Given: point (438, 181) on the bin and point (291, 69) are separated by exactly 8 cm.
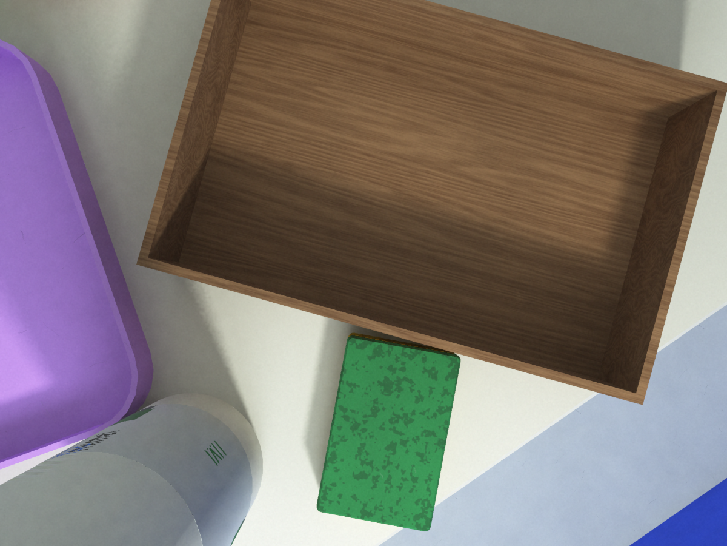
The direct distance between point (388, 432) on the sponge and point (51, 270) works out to 16 cm.
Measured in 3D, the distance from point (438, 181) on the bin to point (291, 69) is 8 cm.
